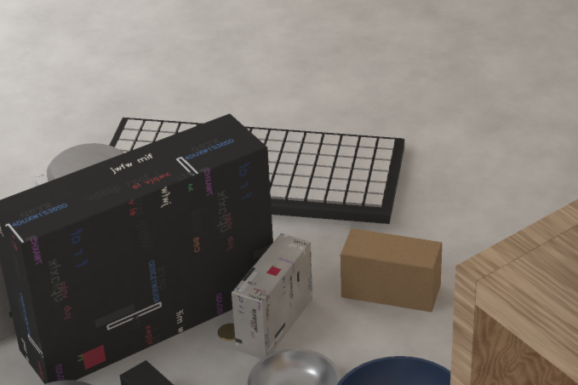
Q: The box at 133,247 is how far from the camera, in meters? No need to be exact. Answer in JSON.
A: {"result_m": 1.17}
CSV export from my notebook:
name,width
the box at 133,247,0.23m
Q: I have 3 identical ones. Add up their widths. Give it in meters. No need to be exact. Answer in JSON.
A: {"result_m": 0.69}
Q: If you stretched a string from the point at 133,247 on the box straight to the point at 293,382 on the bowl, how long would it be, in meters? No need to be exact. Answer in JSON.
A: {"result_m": 0.17}
